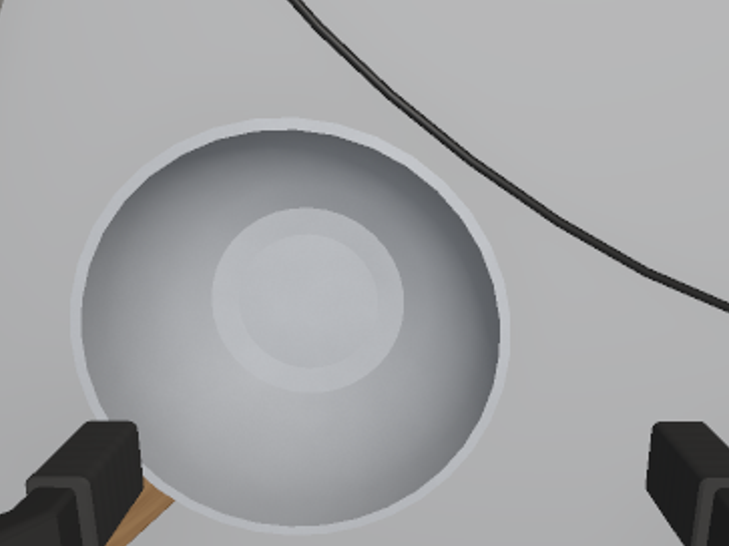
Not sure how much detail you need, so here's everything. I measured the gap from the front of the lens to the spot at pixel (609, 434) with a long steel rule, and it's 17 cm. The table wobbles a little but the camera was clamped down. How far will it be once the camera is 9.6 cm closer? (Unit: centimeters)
7.4 cm
